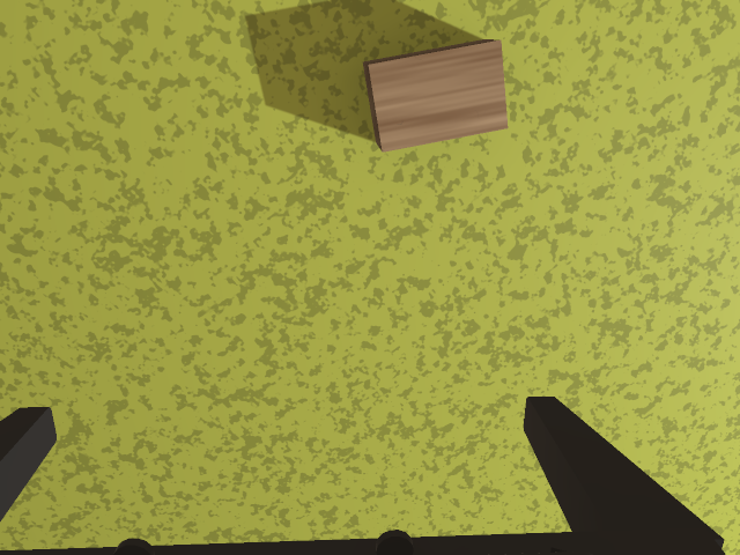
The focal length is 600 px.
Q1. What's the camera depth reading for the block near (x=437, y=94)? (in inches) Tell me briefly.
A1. The block near (x=437, y=94) sits 11.9 inches from the camera.

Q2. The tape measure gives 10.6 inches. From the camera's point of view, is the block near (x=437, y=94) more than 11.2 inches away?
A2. No

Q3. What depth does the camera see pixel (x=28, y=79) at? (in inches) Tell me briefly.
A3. In camera coordinates, pixel (x=28, y=79) has a depth of 10.8 inches.

